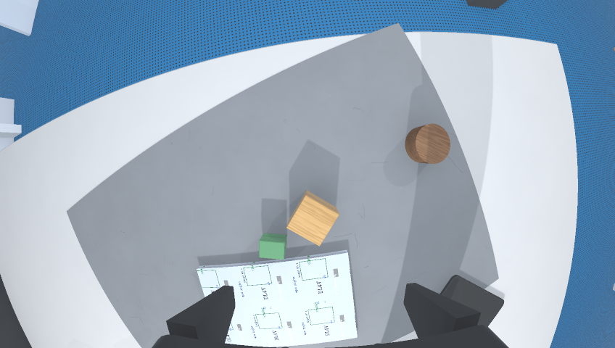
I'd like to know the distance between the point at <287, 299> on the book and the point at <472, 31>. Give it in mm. About 1432 millimetres
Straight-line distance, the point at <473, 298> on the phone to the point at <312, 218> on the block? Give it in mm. About 296 millimetres
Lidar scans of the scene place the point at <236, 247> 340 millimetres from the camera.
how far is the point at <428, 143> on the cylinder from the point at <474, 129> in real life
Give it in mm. About 106 millimetres
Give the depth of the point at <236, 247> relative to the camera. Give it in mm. 340 millimetres
